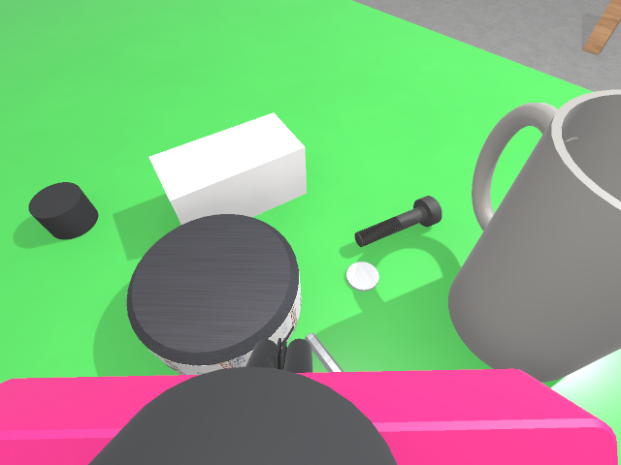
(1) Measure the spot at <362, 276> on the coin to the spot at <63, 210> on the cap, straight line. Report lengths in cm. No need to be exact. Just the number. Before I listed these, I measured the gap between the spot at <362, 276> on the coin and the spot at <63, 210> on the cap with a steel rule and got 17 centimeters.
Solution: 17
